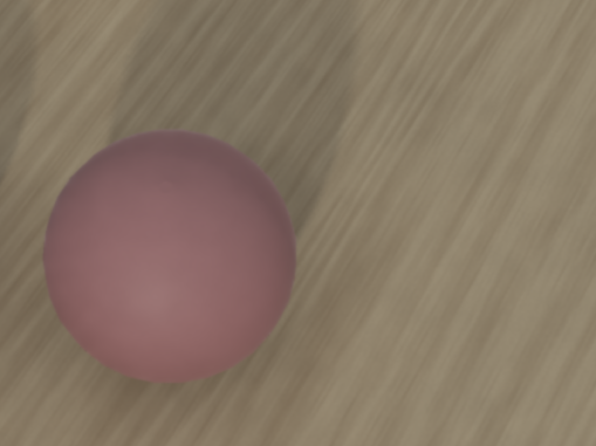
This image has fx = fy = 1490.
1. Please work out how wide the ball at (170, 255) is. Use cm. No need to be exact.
5 cm.
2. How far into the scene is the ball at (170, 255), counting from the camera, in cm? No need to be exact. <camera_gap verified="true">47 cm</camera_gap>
47 cm.
